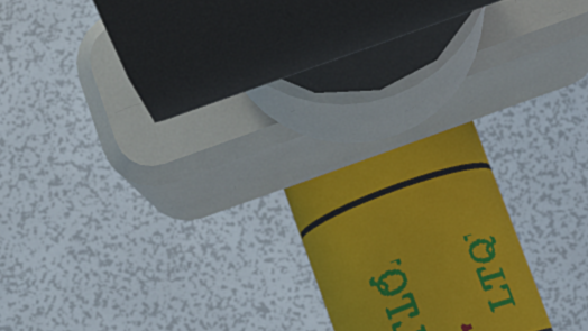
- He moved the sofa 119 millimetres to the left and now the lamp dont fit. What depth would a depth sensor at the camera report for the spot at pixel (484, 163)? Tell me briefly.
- Looks like 466 millimetres.
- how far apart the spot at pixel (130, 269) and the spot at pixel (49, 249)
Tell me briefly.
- approx 43 millimetres
